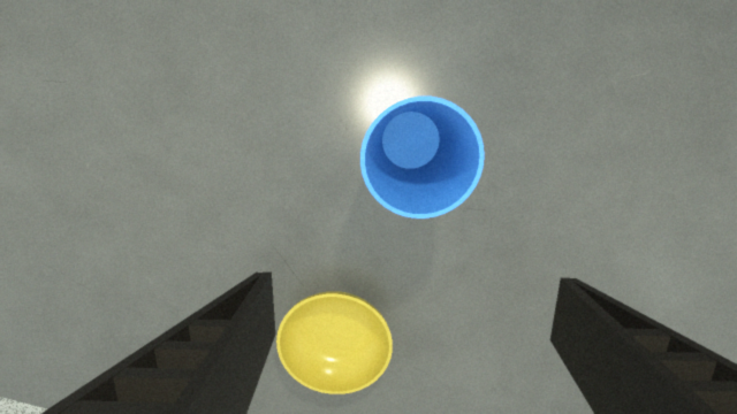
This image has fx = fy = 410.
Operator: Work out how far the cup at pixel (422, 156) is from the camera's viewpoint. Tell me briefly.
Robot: Somewhere near 36.3 cm.
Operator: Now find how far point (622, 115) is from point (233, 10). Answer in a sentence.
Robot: That's roughly 34.2 cm.
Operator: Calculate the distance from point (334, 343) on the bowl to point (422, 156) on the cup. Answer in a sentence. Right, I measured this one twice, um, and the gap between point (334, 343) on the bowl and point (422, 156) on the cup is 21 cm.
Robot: It comes to 21 cm.
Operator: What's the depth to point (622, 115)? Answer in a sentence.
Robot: The depth is 35.3 cm.
